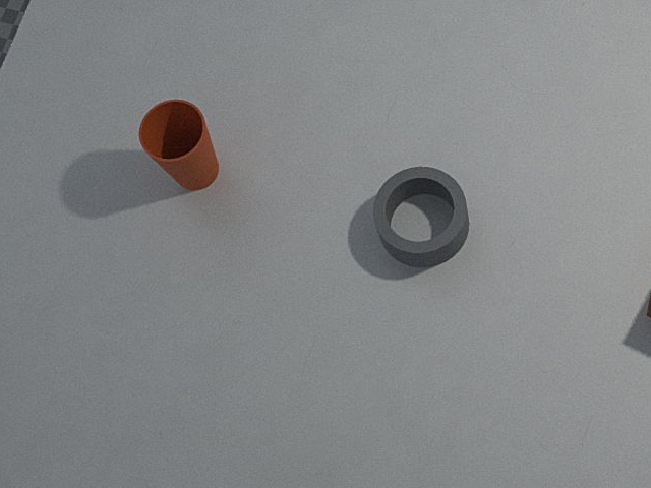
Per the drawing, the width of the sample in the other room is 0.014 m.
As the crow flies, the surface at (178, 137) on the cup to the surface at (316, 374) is 0.32 m.
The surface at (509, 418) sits 1.45 m from the camera.
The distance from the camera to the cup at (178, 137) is 1.59 m.
